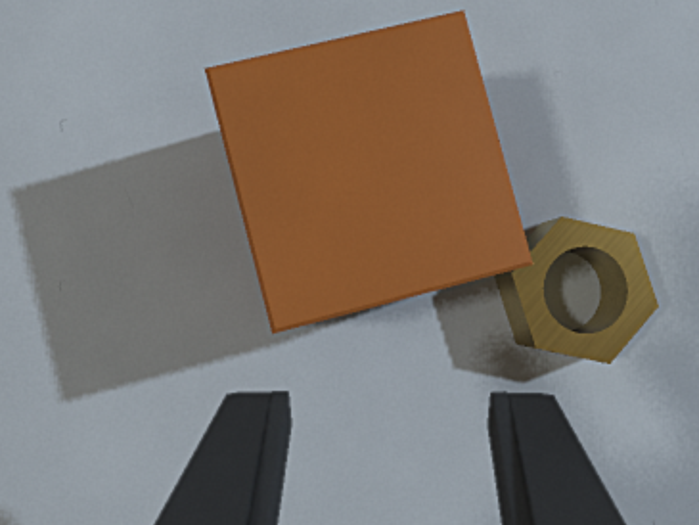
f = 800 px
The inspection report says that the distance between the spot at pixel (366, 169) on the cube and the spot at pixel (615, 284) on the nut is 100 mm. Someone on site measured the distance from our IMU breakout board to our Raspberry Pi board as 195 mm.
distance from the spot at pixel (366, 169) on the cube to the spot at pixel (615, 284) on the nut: 100 mm.
